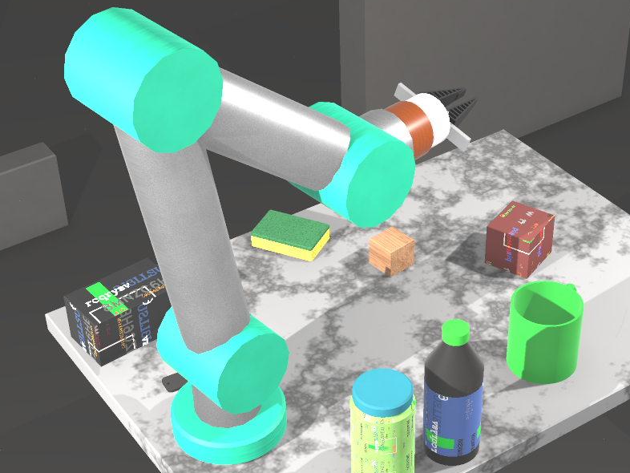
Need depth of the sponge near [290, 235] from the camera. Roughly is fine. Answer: 1.9 m
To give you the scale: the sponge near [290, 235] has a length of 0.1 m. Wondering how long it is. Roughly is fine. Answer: 0.1 m
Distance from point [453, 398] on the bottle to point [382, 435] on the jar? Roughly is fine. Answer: 0.1 m
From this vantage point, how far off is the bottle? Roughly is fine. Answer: 1.5 m
